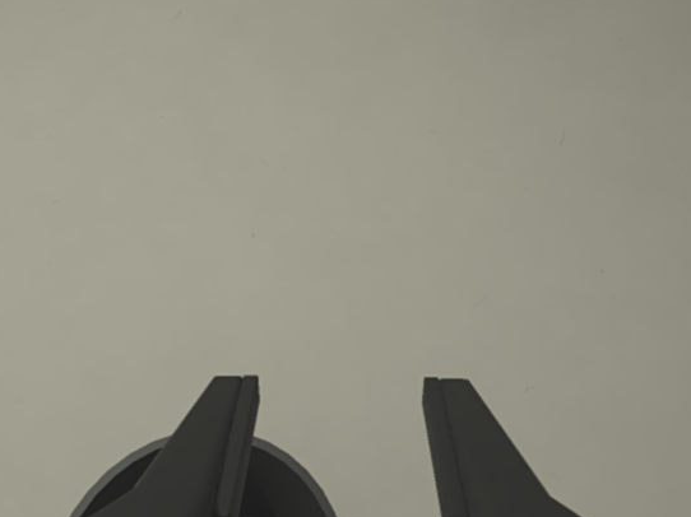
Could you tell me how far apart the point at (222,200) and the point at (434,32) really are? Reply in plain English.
~8.2 inches
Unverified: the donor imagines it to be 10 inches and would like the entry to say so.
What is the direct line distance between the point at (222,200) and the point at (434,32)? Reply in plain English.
approx 8.2 inches
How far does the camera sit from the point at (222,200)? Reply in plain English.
Around 14.1 inches.
